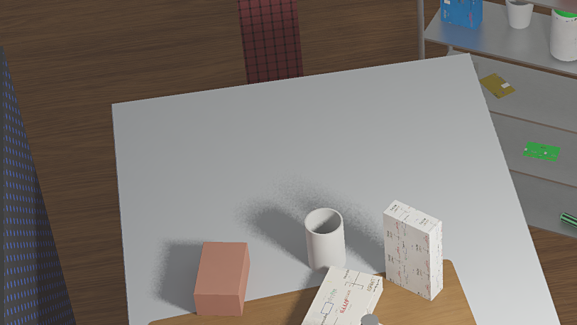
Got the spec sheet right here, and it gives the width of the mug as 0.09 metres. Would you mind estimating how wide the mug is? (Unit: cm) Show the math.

True span ≈ 9.0 cm, as given
So the width is 9.0 cm.
